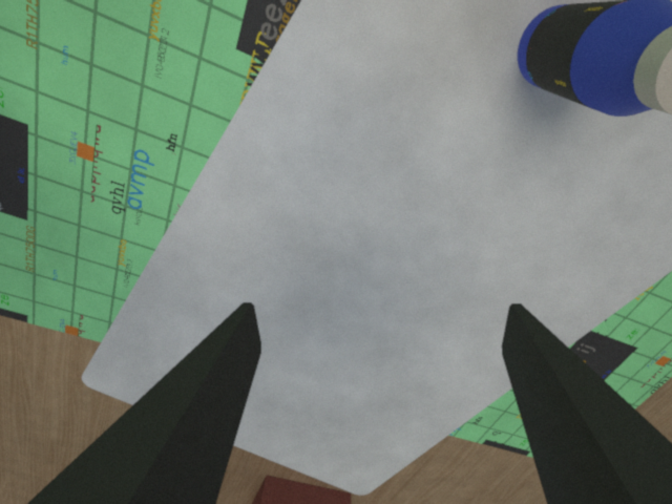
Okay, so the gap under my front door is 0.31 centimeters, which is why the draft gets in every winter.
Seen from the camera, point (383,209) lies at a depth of 29 centimeters.
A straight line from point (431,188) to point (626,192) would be 14.3 centimeters long.
